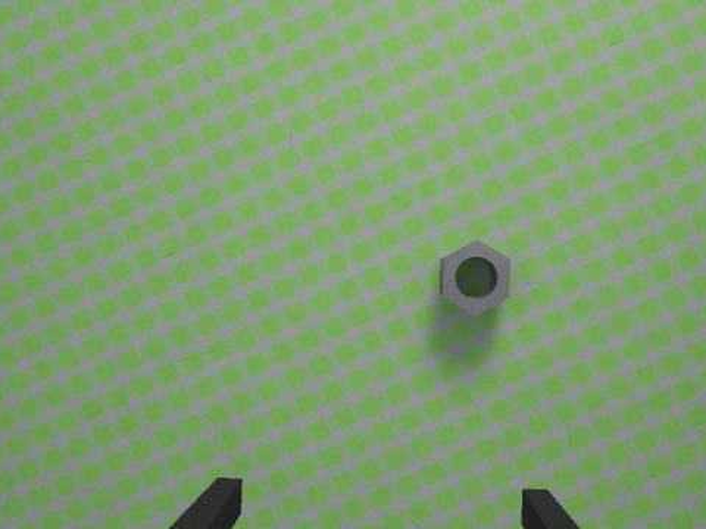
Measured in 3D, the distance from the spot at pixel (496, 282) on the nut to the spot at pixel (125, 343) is 19.4 centimeters.
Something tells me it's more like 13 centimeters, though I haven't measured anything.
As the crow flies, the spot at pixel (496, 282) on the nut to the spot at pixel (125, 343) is 19.4 centimeters.
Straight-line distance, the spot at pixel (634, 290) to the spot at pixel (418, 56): 16.4 centimeters.
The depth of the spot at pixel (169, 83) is 25.4 centimeters.
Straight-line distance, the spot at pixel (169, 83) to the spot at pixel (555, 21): 20.3 centimeters.
